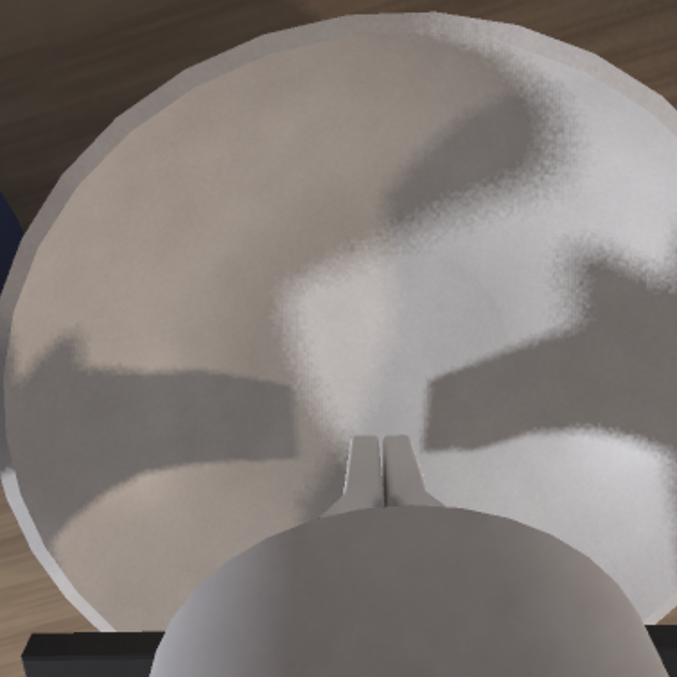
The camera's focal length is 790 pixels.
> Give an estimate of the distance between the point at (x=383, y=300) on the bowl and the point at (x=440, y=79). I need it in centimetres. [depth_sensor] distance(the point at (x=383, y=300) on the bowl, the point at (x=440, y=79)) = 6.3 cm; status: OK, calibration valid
It comes to 6.3 cm.
